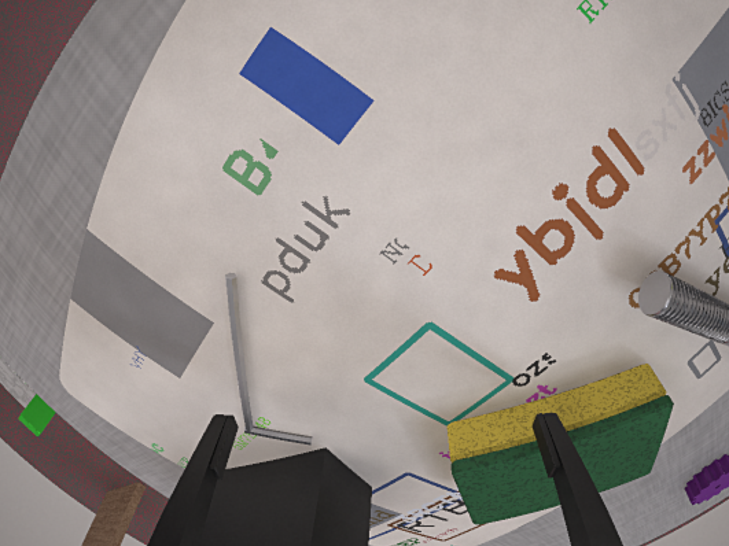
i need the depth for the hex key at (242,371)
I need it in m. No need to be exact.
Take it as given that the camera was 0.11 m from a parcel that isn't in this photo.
0.15
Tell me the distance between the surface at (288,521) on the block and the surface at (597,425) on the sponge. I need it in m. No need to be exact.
0.13
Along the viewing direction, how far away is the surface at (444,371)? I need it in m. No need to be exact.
0.14
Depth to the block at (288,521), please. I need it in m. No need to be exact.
0.14
